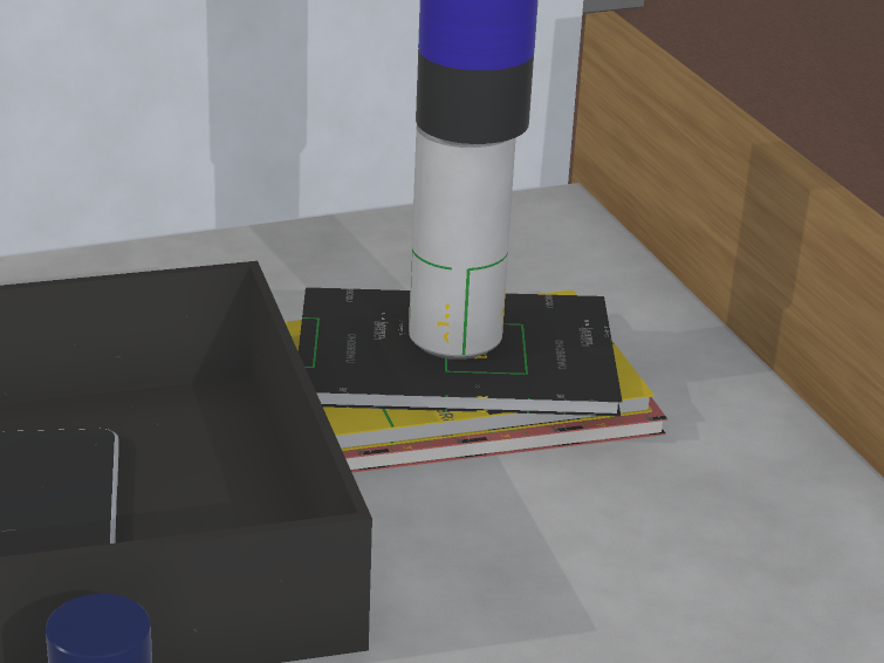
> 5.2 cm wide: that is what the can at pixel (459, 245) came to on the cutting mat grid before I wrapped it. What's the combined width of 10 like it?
52 cm
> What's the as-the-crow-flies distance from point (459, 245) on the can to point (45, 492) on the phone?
25.6 cm
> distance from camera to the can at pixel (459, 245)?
101.3 cm
